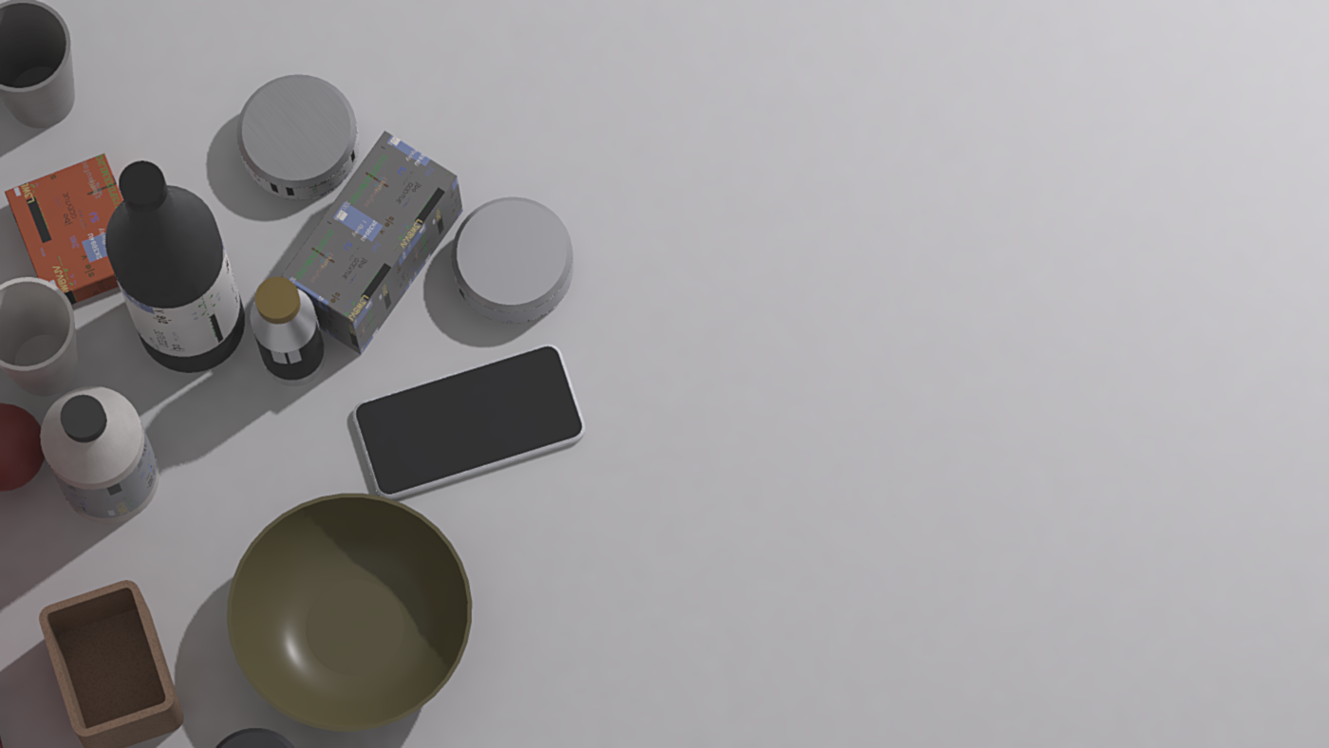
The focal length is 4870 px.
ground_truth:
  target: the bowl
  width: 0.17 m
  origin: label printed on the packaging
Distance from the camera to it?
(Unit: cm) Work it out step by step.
True size: about 17.0 cm (your figure)
Opposite edges: (227, 611), (471, 611)
Size in pixels = 471 - 227 = 244 px
Depth = focal length * true size / size in pixels = 4870 * 17.0 / 244 = 339.3 cm
